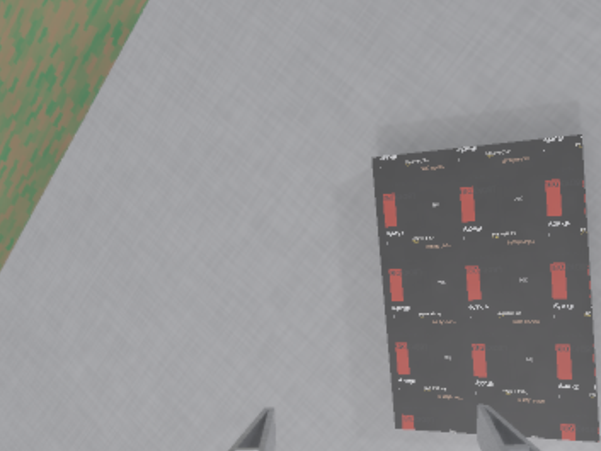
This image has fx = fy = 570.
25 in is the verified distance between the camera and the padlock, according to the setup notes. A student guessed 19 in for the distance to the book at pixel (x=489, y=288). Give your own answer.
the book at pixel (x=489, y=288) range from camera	15 in
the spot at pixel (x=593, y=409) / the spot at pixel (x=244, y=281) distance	11 in
